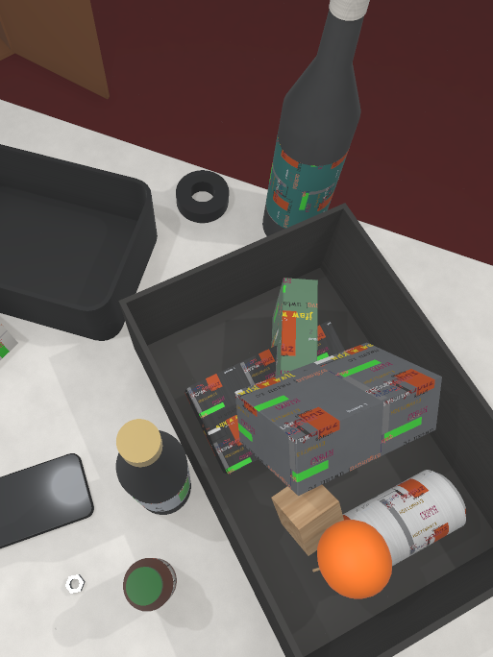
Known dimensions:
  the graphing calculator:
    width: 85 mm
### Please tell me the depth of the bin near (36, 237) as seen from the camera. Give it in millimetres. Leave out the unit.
663

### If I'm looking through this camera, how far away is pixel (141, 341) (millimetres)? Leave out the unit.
488

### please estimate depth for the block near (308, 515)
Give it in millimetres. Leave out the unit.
459

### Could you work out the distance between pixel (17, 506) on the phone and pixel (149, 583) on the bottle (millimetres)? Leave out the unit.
194

